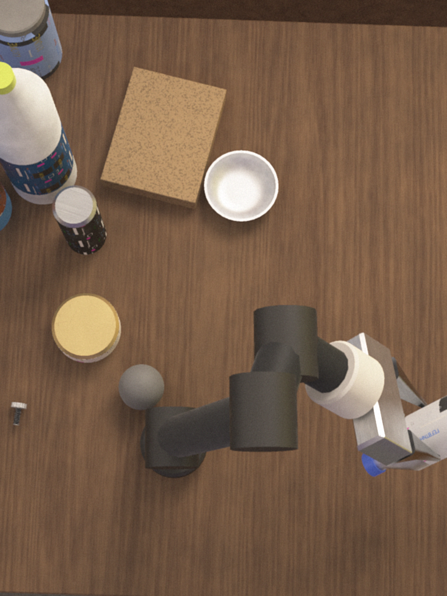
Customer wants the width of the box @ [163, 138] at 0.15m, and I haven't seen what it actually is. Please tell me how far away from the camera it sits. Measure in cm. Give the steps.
Real size ≈ 13.0 cm
Endpoints: (116, 124), (211, 150)
Size in the image = √((211 - 116)² + (150 - 124)²) = 98 px
Focal length ≈ 1080 px
Depth = focal length × real size / size in the image = 1080 × 13.0 / 98 = 143.3 cm
